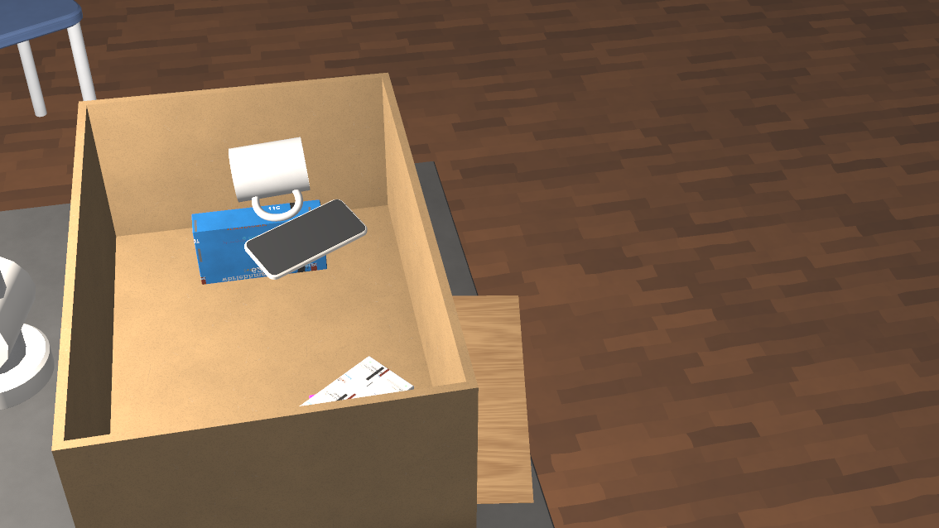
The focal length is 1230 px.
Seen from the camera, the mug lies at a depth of 158 cm.
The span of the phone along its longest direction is 15 cm.
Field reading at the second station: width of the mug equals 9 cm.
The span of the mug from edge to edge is 9 cm.
